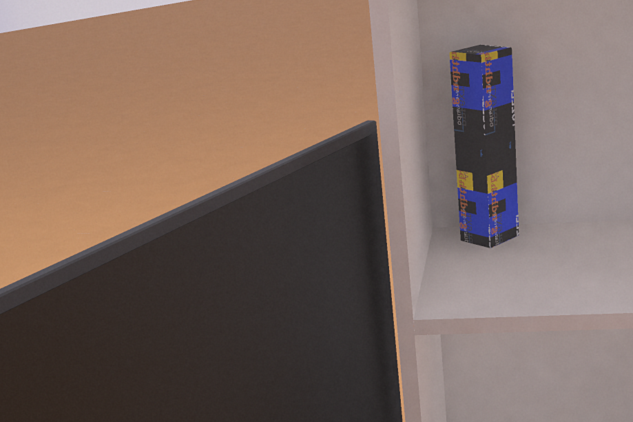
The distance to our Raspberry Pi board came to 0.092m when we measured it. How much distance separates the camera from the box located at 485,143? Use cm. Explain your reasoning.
Physical span: about 18.9 cm
Opposite edges: (480, 45), (492, 247)
Span in pixels = sqrt((492 - 480)^2 + (247 - 45)^2) = 202 px
Focal length: about 1020 px
Distance = focal length * physical span / span in pixels = 1020 * 18.9 / 202 = 95.4 cm
